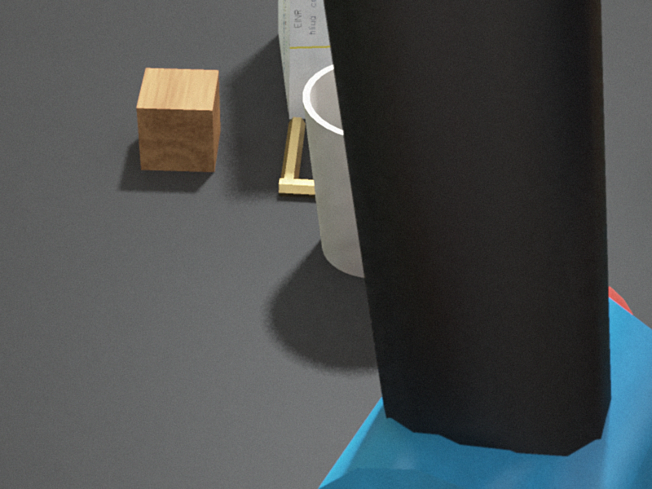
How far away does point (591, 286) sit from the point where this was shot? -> It's 33.8 cm away.
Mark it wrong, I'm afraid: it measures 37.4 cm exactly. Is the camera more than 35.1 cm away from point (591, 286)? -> Yes.
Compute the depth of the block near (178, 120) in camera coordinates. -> Depth: 78.7 cm.
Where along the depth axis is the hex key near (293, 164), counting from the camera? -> 80.2 cm.
